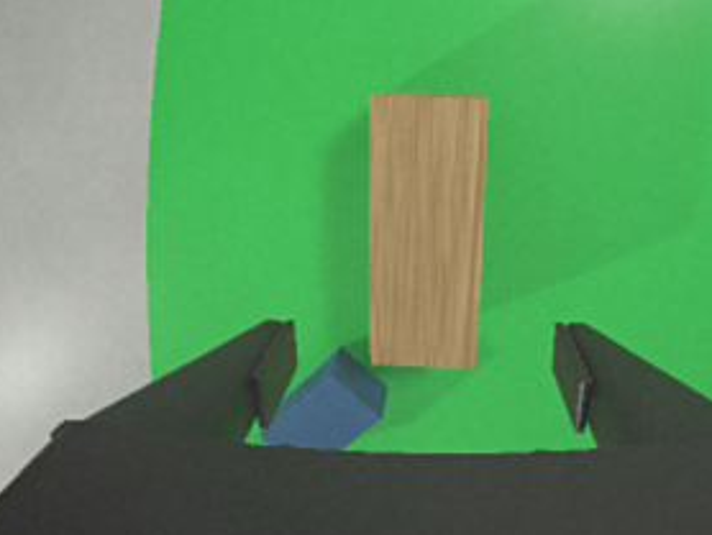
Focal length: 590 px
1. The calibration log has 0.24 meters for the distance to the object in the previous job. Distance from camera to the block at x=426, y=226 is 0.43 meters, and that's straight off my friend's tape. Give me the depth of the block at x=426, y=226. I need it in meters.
0.43 meters
